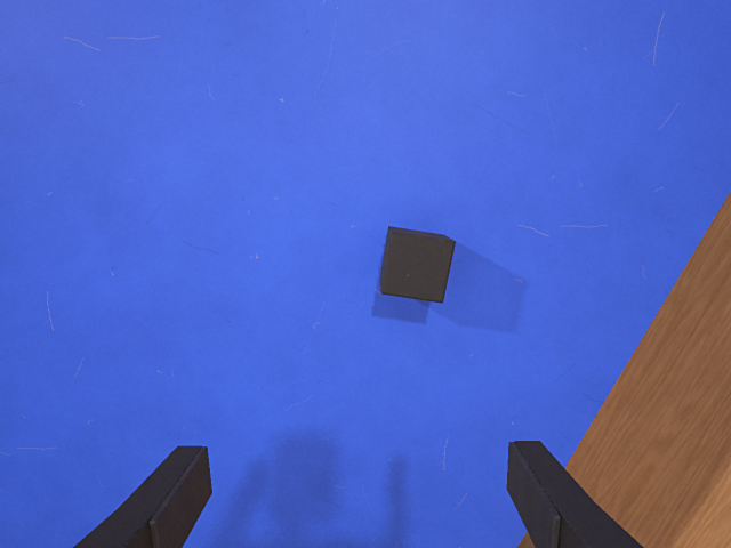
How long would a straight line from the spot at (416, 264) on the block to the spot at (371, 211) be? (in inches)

2 inches.

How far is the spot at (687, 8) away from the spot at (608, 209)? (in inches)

4.4 inches.

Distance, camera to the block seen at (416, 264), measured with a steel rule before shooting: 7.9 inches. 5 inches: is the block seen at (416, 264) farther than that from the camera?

Yep.

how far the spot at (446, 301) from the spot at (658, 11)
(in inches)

7.9 inches.

